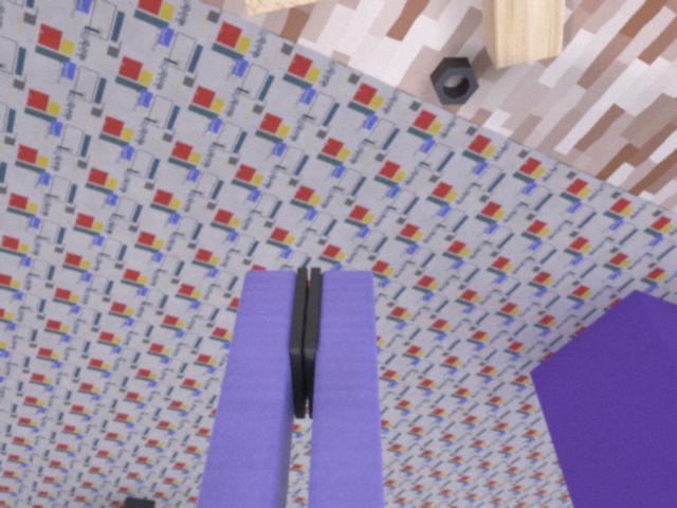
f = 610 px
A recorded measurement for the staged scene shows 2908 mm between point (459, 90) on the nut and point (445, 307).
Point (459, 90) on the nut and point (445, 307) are 2908 mm apart.
